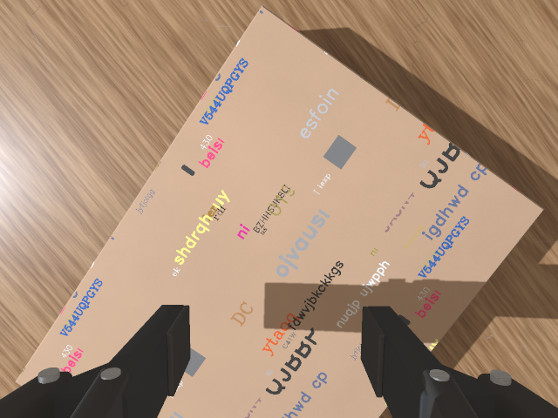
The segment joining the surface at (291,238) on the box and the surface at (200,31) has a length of 4.6 in.
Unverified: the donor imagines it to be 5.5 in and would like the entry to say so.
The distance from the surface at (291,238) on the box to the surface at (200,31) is 4.6 in.
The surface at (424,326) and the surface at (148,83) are 7.2 in apart.
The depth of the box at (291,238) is 6.7 in.
